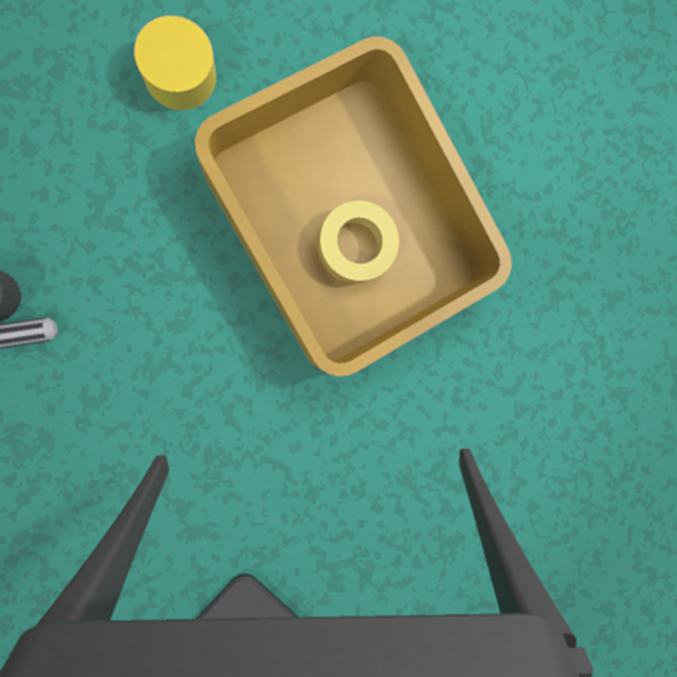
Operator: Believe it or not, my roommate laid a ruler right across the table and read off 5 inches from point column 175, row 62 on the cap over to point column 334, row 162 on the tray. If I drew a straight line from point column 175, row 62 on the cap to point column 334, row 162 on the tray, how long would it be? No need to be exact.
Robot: 5 inches
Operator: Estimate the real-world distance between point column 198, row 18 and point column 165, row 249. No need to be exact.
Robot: 7 inches
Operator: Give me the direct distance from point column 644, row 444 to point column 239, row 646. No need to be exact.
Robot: 18 inches
